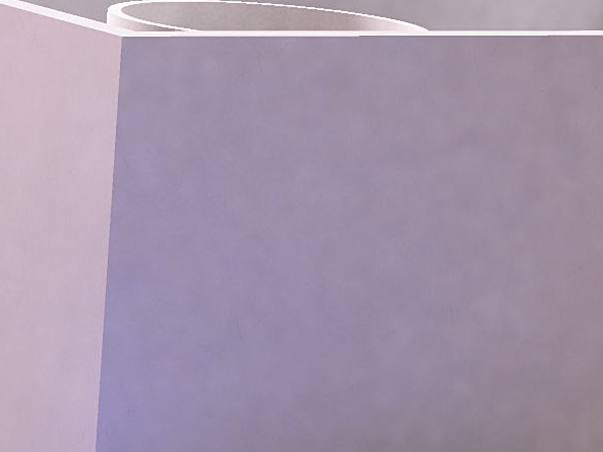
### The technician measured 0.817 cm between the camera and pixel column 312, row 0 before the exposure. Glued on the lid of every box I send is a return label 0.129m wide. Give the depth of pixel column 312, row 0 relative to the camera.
I think there's been a mix-up: it looks like 0.817m, not 0.817 cm.

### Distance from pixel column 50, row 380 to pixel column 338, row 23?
0.186m.

